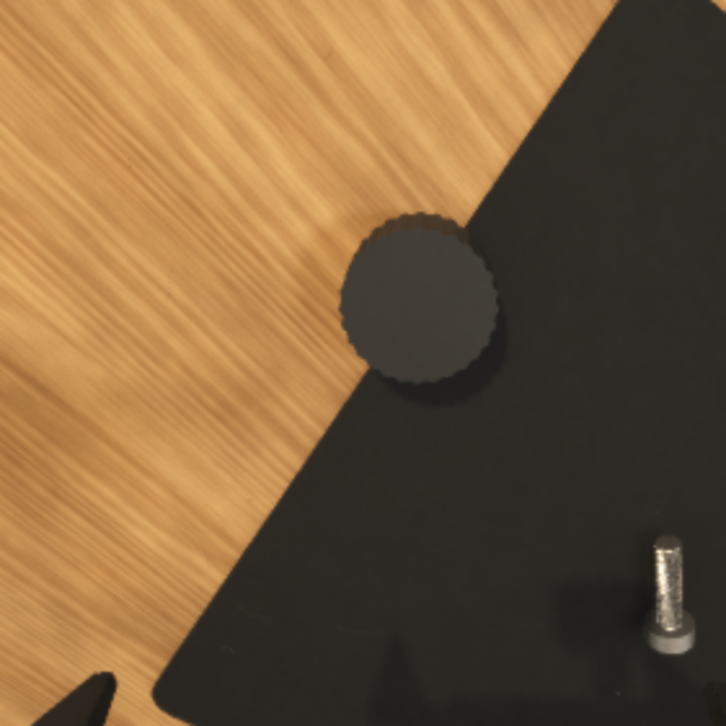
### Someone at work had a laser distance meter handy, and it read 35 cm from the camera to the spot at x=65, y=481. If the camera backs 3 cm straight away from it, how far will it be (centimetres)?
38 cm

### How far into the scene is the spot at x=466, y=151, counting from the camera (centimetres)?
Roughly 27.9 cm

